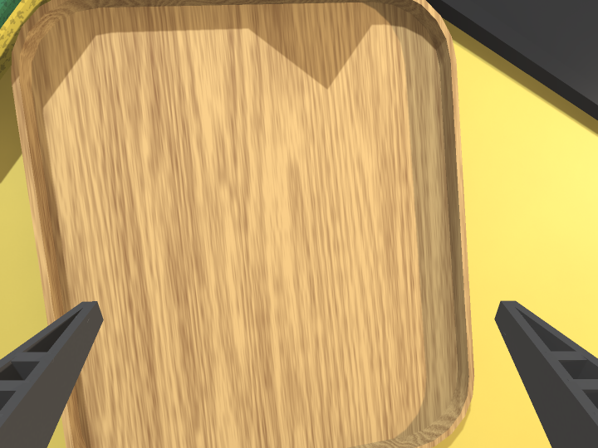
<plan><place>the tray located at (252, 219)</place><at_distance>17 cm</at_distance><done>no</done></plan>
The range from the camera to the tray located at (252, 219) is 20 cm.
